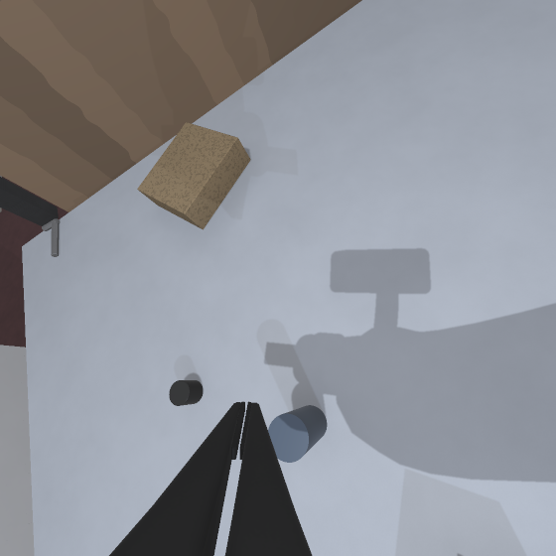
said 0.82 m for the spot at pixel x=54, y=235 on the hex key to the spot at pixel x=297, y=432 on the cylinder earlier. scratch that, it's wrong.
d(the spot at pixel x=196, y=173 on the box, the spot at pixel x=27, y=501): 0.68 m
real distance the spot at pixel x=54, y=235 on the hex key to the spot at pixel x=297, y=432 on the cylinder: 0.449 m
